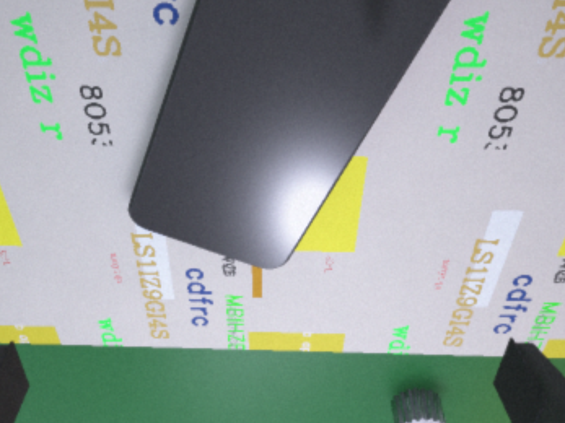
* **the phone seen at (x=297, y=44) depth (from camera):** 18.7 centimeters
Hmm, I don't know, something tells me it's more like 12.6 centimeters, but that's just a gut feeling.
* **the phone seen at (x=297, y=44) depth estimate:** 18.7 centimeters
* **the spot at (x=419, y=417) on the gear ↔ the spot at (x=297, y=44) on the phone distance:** 22.2 centimeters
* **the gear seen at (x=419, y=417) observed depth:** 30.4 centimeters
